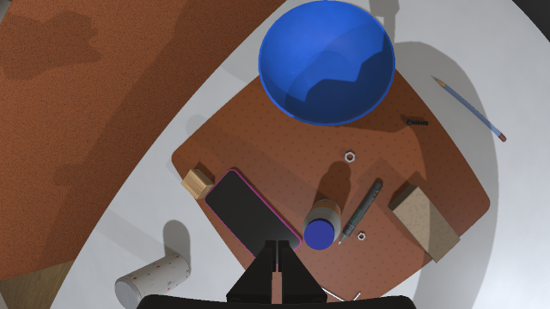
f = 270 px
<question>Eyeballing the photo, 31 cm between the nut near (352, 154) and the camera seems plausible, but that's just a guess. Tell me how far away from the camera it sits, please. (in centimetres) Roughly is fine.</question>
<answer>35</answer>
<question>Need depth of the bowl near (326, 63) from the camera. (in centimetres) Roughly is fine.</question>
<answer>36</answer>
